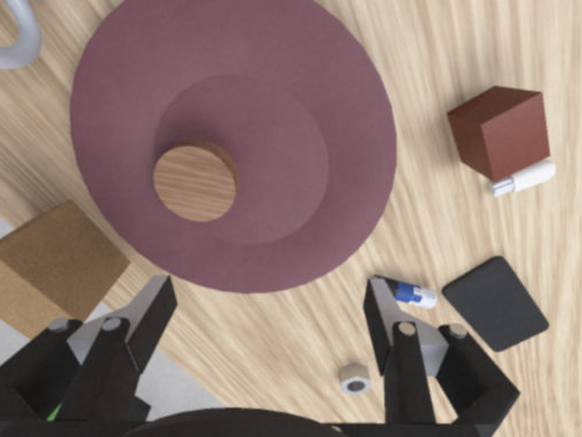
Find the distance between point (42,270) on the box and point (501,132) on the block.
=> Roughly 332 millimeters.
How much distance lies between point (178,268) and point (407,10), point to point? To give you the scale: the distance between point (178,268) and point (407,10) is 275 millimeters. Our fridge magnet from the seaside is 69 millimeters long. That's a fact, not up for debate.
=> 275 millimeters.
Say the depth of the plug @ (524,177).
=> Roughly 239 millimeters.
